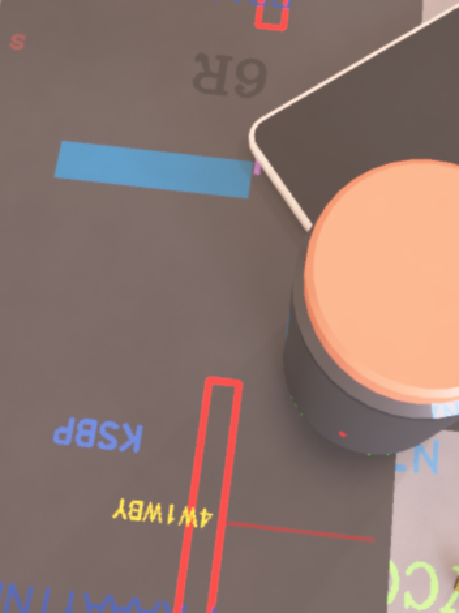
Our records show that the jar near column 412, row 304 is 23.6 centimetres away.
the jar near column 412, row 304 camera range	23.6 centimetres.
